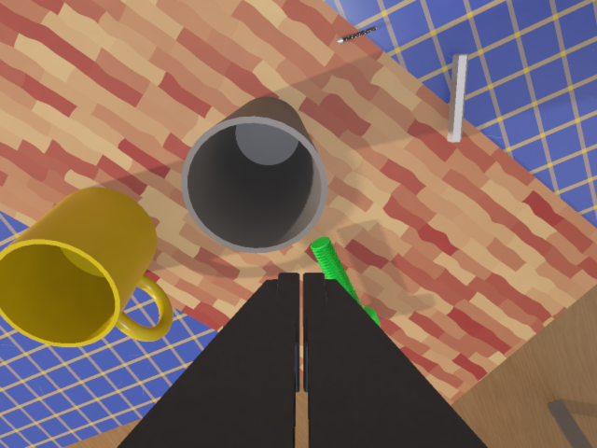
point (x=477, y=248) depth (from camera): 0.36 metres.
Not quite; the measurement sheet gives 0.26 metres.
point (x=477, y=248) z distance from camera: 0.26 metres.
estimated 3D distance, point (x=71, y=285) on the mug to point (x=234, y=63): 0.146 metres.
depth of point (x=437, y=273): 0.267 metres.
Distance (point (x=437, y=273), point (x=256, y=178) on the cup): 0.123 metres.
